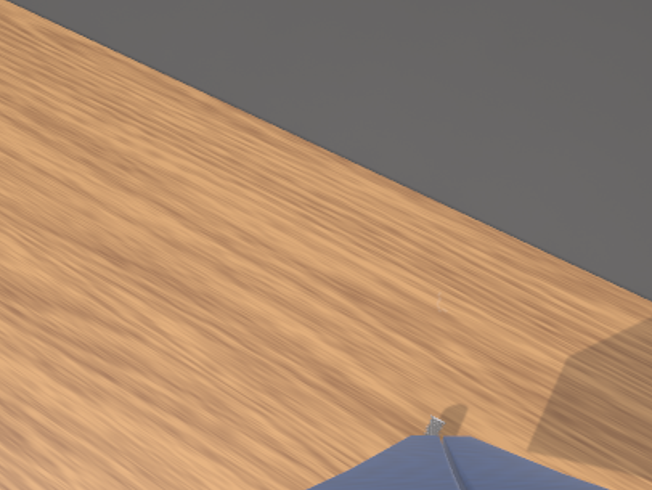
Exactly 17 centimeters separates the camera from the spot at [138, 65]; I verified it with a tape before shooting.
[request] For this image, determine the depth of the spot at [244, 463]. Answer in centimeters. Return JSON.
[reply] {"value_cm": 12.8}
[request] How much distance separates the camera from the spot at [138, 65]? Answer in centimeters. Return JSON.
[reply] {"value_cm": 17}
